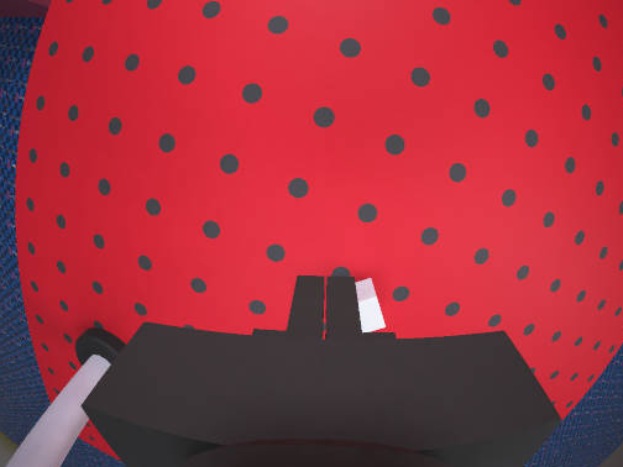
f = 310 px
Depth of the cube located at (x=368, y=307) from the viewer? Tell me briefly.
22.8 centimeters from the camera.
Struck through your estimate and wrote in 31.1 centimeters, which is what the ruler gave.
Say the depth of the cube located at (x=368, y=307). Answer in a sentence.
That's 31.1 centimeters.
